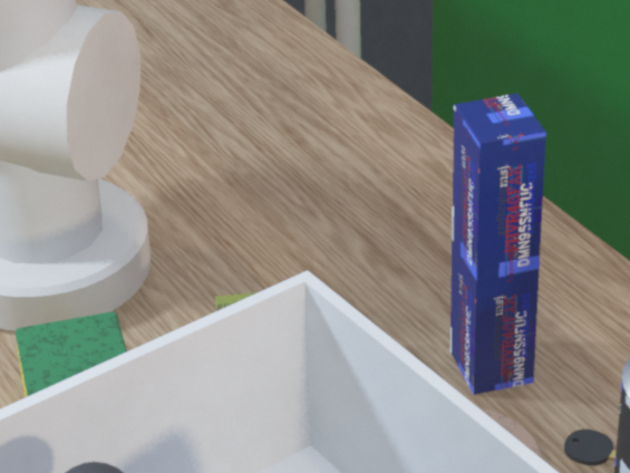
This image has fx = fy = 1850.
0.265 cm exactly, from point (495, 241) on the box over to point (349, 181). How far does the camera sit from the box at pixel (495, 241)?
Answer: 1.038 metres
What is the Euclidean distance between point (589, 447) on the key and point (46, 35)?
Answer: 0.391 metres
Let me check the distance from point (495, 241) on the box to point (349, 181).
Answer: 0.265 cm can't be right. It looks like about 0.265 metres.
